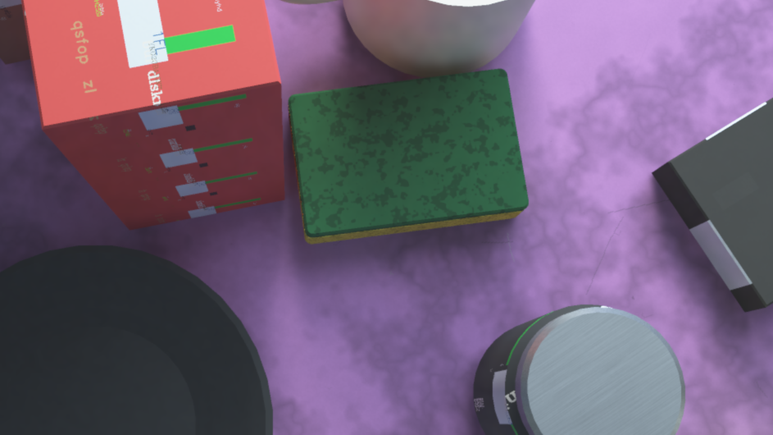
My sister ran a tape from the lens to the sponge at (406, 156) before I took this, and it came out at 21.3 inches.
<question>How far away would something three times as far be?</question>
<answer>63.9 inches</answer>
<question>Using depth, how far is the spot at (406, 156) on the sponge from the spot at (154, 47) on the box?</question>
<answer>approximately 7.7 inches</answer>
